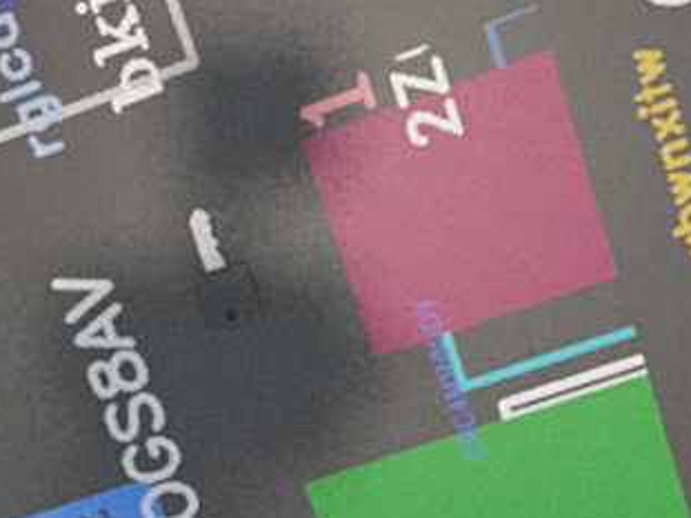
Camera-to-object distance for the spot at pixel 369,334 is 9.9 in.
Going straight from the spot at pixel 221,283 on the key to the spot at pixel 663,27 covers 4.6 in.
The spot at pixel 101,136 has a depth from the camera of 9.6 in.
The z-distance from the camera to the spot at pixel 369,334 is 9.9 in.
